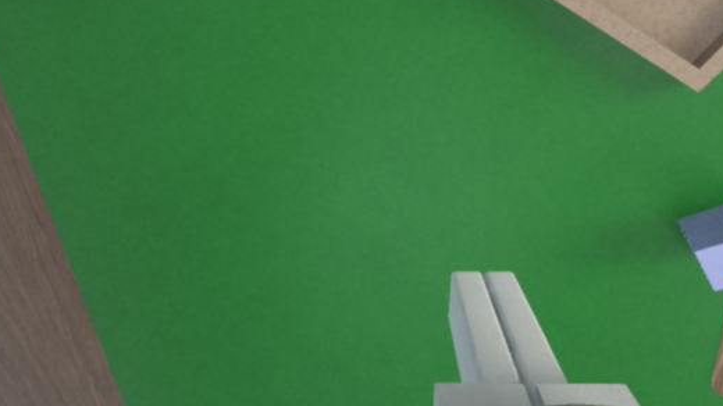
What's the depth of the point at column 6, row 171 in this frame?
163.9 centimeters
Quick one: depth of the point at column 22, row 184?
164.3 centimeters
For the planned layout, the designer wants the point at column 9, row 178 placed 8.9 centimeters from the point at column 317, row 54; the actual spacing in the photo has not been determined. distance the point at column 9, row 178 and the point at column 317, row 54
192.2 centimeters
